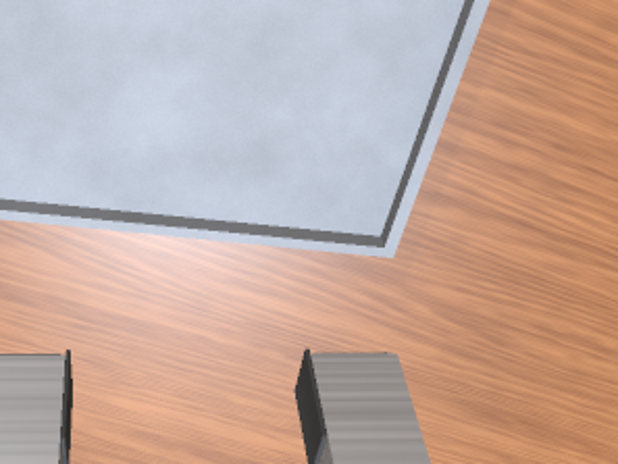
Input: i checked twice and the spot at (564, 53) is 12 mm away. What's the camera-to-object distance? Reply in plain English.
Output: It looks closer to 367 mm, so I'd double-check that 12 mm.
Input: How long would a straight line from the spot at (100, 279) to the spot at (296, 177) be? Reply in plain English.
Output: approx 121 mm
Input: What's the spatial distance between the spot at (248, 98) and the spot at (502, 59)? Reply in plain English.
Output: That's roughly 110 mm.
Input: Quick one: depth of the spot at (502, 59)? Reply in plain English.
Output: It's 365 mm away.
